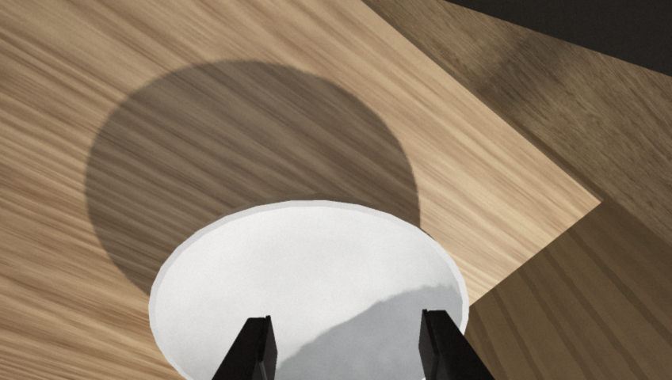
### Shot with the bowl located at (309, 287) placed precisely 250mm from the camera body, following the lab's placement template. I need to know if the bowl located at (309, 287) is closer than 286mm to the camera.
Yes

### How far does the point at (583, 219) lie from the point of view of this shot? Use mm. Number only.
638

